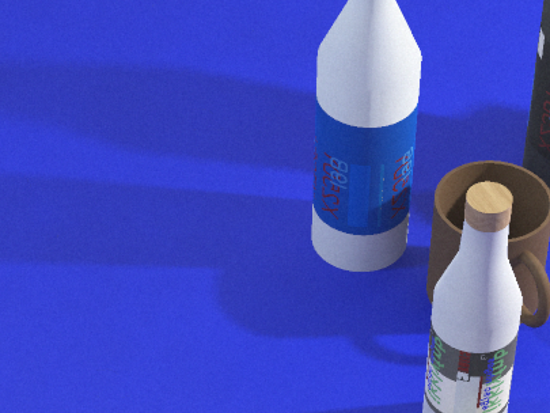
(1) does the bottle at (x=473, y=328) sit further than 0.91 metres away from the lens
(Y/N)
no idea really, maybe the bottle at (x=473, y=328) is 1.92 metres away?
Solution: Y
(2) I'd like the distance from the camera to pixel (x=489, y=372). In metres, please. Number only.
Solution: 1.37
